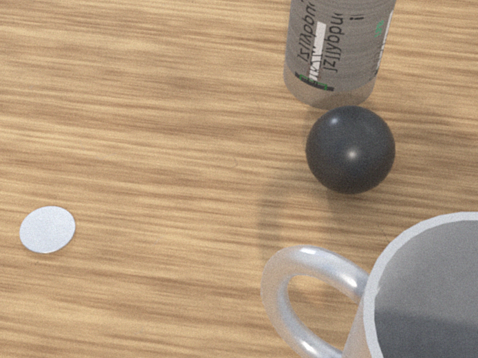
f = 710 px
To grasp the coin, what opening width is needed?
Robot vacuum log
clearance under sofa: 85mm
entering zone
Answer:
26mm
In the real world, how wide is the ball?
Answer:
41mm
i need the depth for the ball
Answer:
322mm
